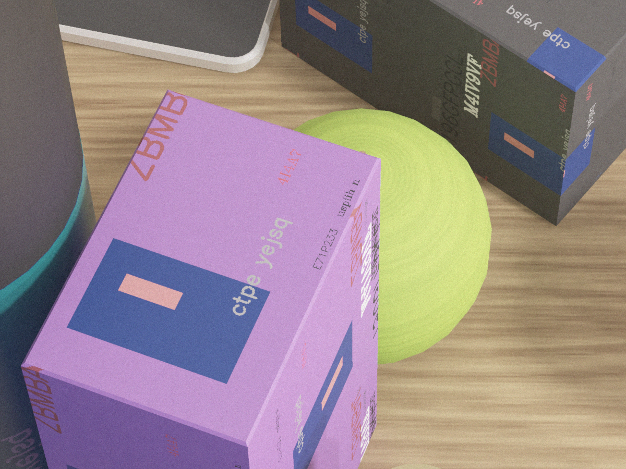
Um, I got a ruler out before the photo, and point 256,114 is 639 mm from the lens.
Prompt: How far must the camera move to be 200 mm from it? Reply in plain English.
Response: It works out to 439 mm.

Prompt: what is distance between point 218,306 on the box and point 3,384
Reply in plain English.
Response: 63 mm

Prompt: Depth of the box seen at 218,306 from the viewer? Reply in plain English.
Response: Depth: 459 mm.

